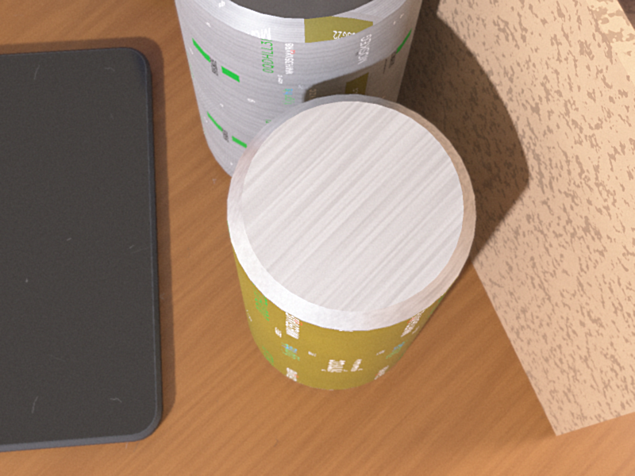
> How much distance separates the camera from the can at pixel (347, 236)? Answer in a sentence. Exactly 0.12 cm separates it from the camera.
That 0.12 cm doesn't fit this picture. I'd estimate 24 cm.
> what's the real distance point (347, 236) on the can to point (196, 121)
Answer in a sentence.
It comes to 15.8 cm.
